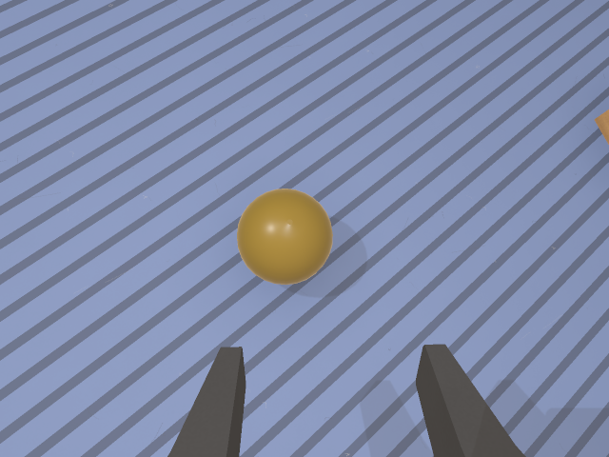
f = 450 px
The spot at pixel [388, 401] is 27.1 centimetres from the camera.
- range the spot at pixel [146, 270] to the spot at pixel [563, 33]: 38.5 centimetres
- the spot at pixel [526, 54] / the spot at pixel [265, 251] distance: 28.6 centimetres
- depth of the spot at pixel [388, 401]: 27.1 centimetres
